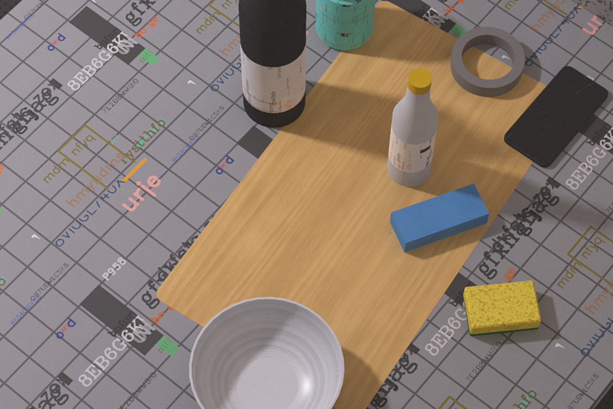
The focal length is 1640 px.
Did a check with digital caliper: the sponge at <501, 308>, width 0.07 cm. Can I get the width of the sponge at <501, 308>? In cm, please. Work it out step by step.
0.07 cm can't be right, so I'll go by the picture.
Distance from the camera ~ 214.8 cm
Edges: (499, 283), (504, 332)
Size in the image = sqrt((504 - 499)**2 + (332 - 283)**2) = 49 px
True size = distance from the camera * size in the image / focal length = 214.8 * 49 / 1640 = 6.4 cm
